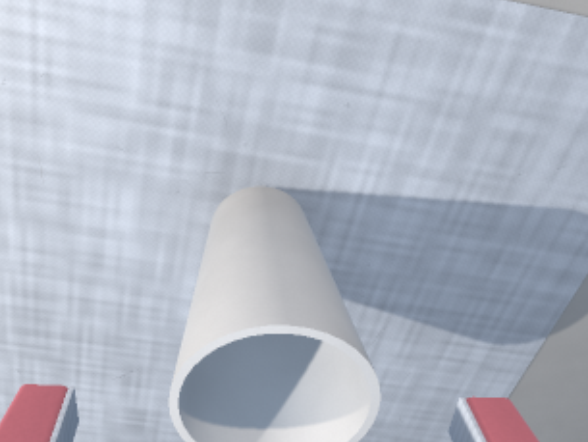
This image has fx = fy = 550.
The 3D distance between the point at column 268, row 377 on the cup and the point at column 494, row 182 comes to 139 millimeters.
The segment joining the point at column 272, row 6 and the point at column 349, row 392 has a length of 148 millimeters.
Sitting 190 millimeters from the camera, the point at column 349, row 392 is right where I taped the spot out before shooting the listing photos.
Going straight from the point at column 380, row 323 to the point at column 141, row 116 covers 164 millimeters.
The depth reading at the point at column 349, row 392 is 190 millimeters.
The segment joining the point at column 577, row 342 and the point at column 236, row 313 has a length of 240 millimeters.
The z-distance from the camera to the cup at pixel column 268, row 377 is 217 millimeters.
